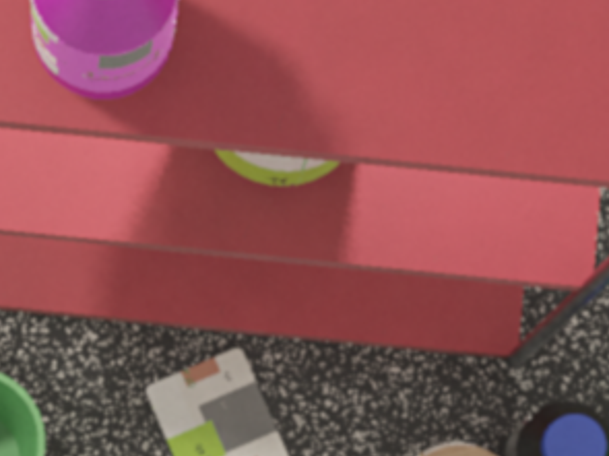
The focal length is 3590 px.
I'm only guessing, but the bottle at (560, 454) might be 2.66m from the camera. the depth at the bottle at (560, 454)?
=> The camera sees the bottle at (560, 454) at a depth of 1.76m.
